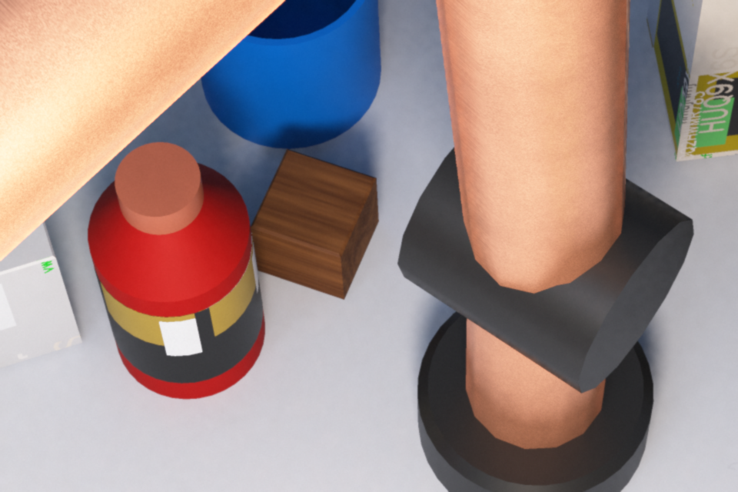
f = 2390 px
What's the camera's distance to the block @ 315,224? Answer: around 91.8 centimetres
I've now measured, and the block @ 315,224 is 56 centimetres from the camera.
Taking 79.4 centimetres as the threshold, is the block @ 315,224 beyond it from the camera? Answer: no
